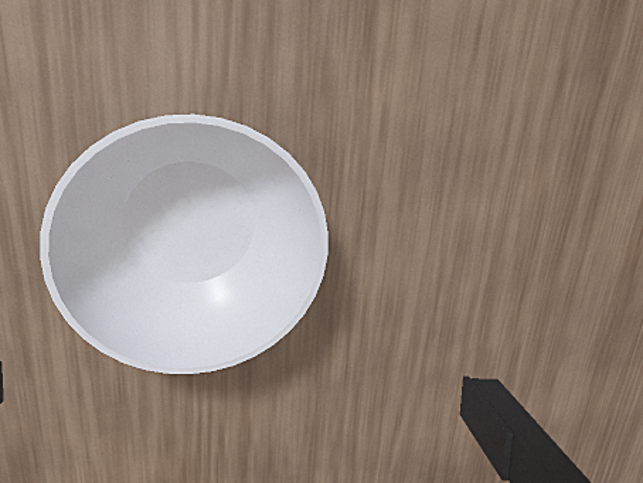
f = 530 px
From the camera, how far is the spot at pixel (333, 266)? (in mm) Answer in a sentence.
I'd say 272 millimeters.
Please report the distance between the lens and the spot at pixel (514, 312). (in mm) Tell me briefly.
Depth: 313 millimeters.
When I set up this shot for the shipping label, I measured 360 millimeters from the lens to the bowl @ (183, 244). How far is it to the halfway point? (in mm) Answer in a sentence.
It works out to 180 millimeters.
